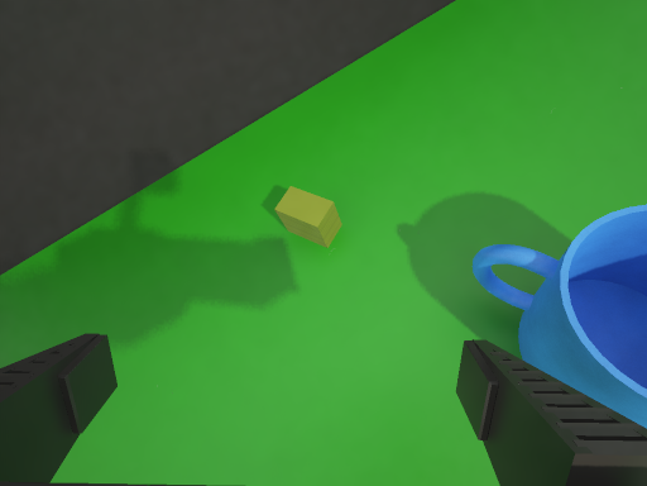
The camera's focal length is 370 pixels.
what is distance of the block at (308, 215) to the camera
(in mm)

272 millimeters

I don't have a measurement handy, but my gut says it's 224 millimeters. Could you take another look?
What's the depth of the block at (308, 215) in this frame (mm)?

272 millimeters

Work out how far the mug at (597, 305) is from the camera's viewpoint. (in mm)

227 millimeters

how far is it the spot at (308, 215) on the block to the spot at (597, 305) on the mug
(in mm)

191 millimeters

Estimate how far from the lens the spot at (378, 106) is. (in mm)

353 millimeters

